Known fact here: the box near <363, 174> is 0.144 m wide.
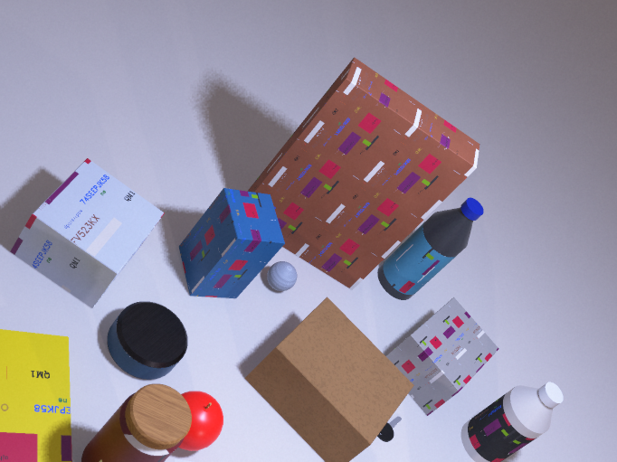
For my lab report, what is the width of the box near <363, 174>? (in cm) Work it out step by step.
Physical size ≈ 14.4 cm (as stated)
Answer: 14.4 cm
